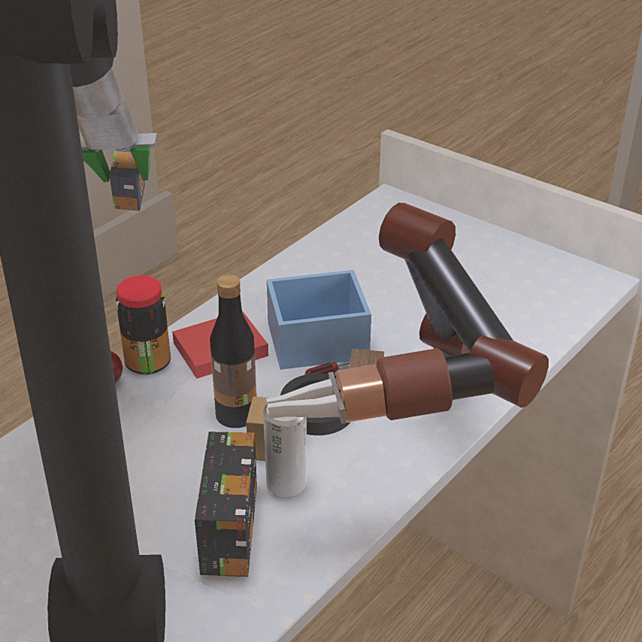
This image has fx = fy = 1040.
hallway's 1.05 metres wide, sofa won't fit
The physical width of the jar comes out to 0.07 metres.
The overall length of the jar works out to 0.15 metres.
